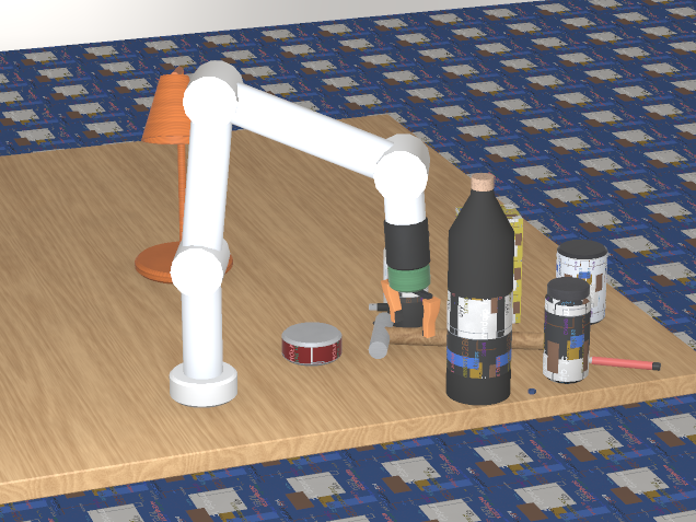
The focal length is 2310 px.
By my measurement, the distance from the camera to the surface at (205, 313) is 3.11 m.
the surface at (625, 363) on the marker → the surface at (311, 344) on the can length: 0.44 m.
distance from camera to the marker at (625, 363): 3.26 m.
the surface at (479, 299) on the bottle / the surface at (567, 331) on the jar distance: 0.16 m.
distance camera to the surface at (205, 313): 3.11 m.
